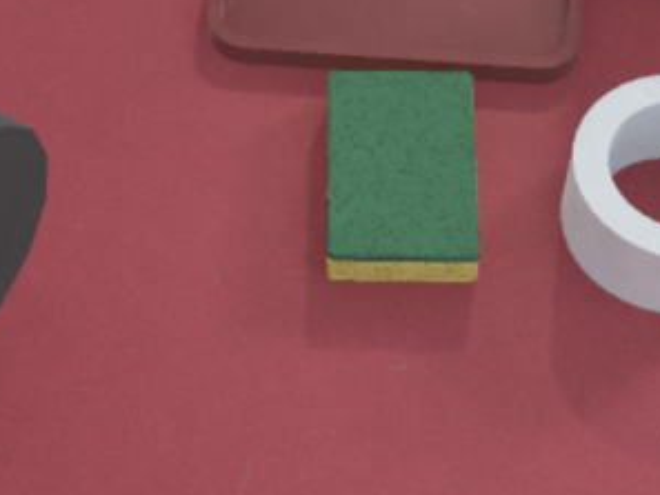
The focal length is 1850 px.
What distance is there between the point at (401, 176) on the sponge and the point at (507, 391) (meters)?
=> 0.119 m
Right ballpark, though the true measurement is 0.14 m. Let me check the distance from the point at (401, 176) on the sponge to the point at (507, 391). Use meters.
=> 0.14 m
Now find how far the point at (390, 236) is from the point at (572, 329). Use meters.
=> 0.115 m
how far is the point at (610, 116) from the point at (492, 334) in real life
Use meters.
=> 0.142 m
